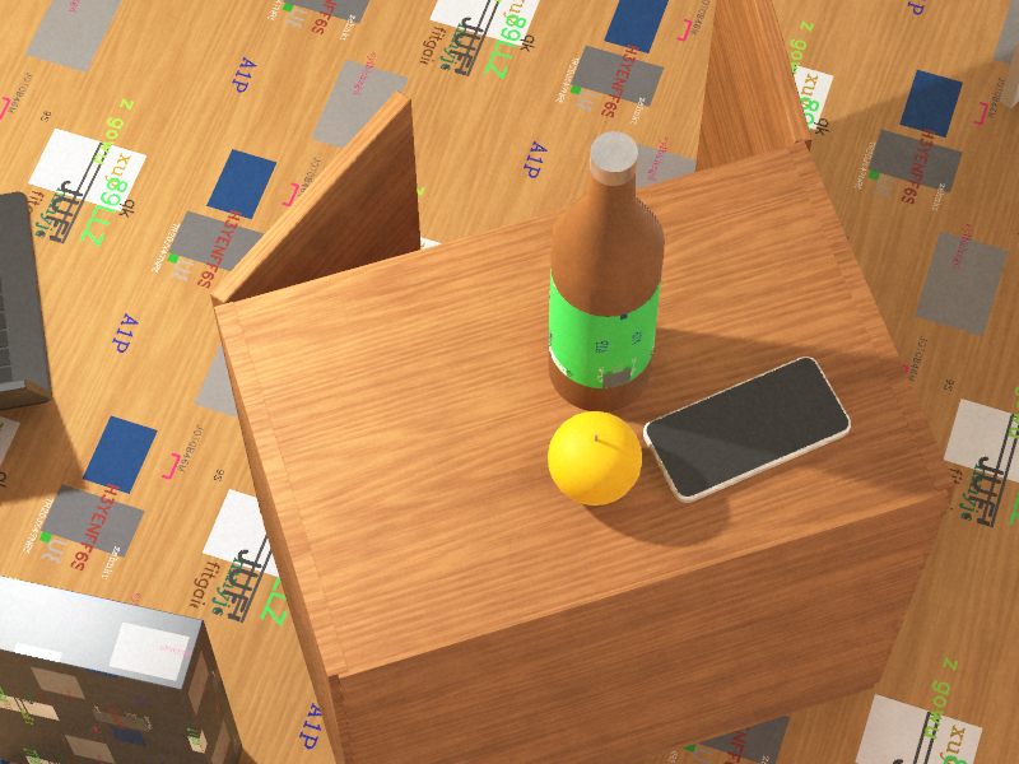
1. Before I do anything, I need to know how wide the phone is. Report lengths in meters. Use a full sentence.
The span of the phone from edge to edge is 0.07 m.
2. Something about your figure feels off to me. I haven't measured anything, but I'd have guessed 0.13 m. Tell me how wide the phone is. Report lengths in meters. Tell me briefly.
For the phone, the width is 0.07 m.
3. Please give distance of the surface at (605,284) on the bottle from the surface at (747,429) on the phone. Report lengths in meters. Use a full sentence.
The segment joining the surface at (605,284) on the bottle and the surface at (747,429) on the phone has a length of 0.21 m.
